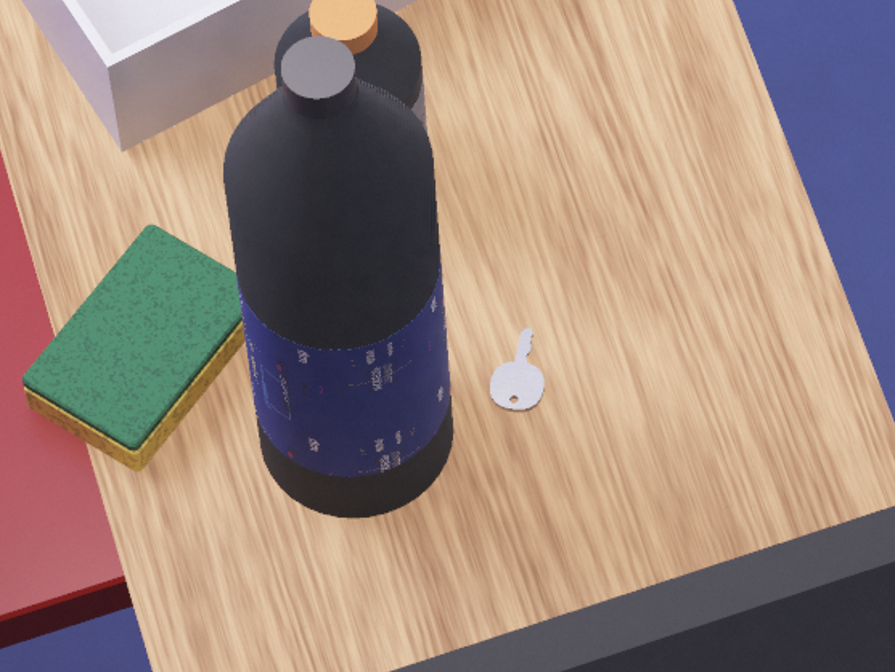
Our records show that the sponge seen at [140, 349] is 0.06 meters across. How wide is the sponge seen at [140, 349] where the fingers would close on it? 0.06 meters
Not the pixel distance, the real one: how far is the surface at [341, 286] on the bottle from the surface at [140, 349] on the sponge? 0.19 meters
